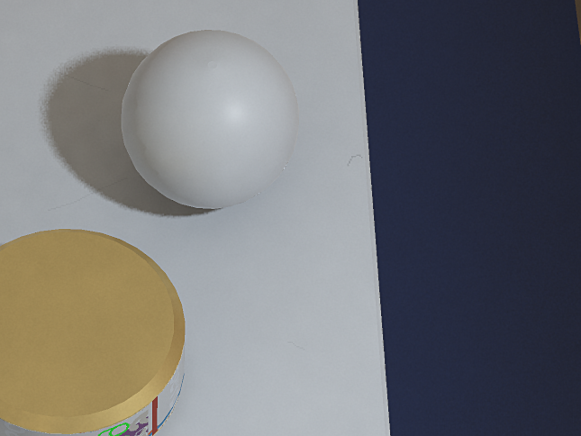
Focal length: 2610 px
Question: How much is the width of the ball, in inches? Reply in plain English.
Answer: Around 2.6 inches, I'd say.

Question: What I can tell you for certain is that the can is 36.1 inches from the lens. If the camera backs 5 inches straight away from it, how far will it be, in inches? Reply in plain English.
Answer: That would be 41.1 inches.

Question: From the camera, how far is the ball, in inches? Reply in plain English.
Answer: 37.1 inches.

